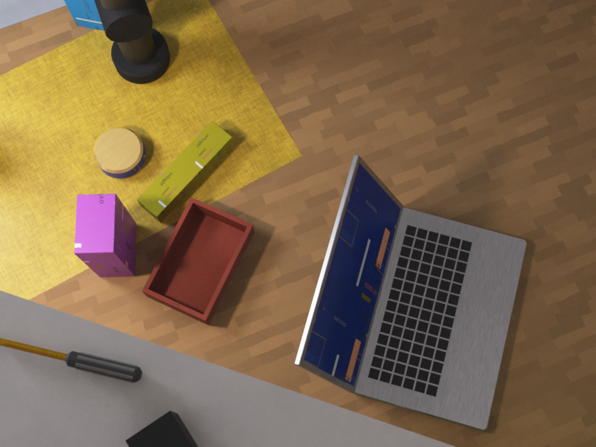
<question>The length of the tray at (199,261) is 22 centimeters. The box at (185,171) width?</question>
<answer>6.7 centimeters wide.</answer>
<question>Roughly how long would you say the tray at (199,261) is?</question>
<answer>22 centimeters, going by the figure you gave.</answer>
